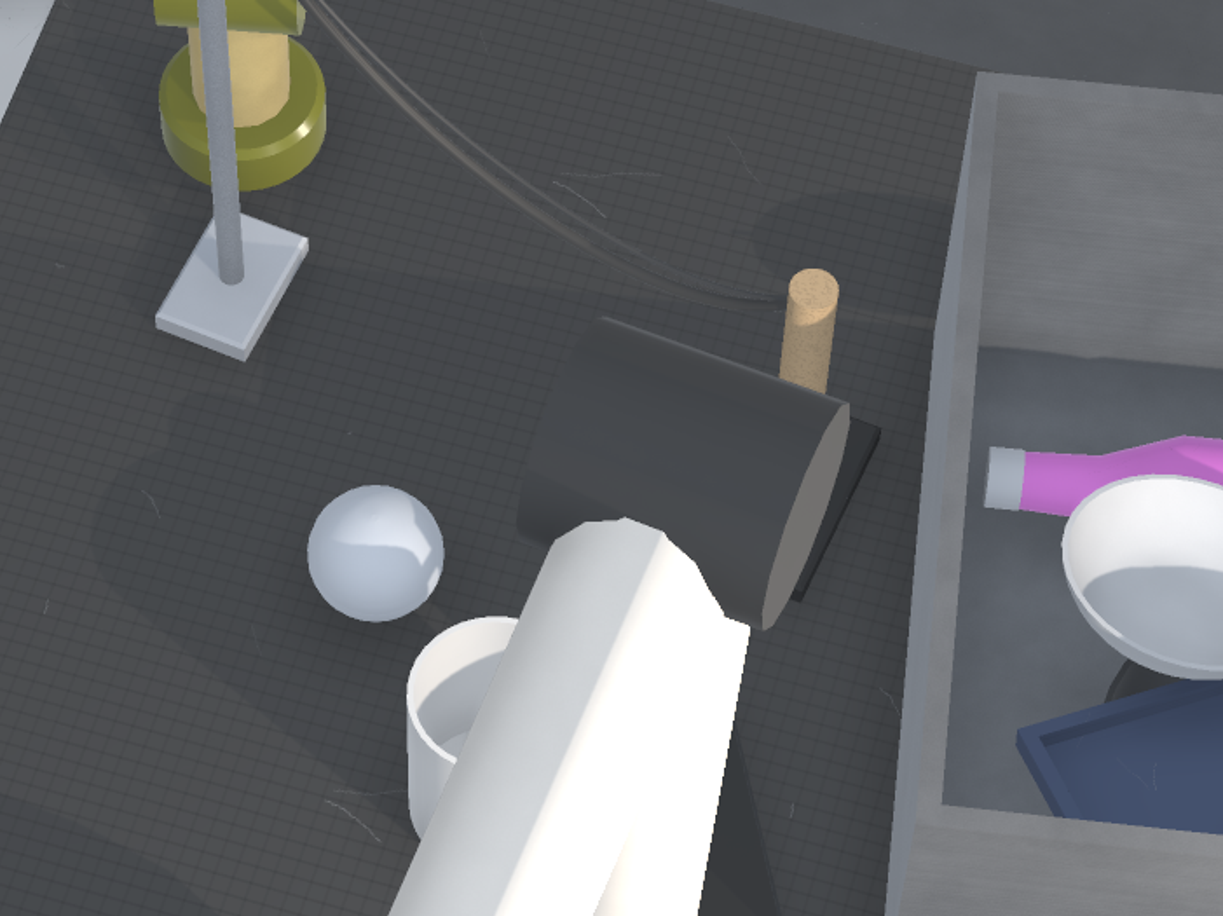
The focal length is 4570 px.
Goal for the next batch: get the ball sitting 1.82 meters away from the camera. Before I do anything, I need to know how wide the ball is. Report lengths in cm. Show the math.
Distance ≈ 221.2 cm
Opposite edges: (316, 524), (435, 583)
Size in pixels = sqrt((435 - 316)^2 + (583 - 524)^2) = 133 px
Real size = distance * size in pixels / focal length = 221.2 * 133 / 4570 = 6.4 cm
